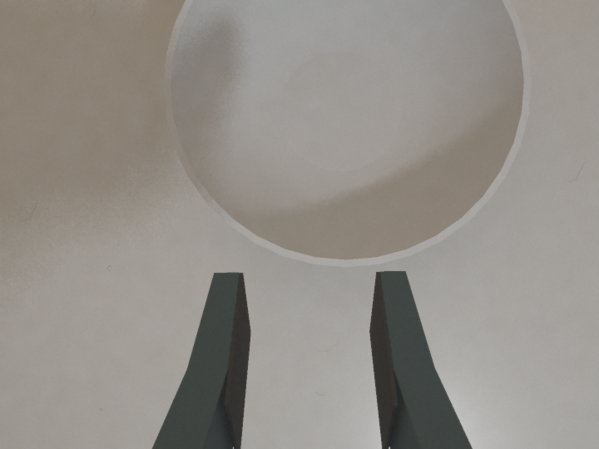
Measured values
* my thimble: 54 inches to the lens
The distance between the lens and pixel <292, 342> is 10.9 inches.
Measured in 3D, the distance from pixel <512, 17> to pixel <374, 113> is 3 inches.
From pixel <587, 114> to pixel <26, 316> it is 12 inches.
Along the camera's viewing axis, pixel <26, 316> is 11 inches out.
